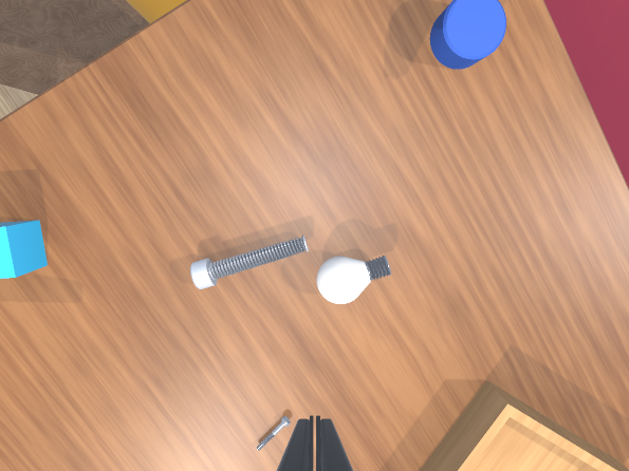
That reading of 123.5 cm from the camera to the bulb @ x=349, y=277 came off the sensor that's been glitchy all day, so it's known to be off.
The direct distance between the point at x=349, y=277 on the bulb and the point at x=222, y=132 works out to 10.3 cm.
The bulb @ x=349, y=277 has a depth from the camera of 20.8 cm.
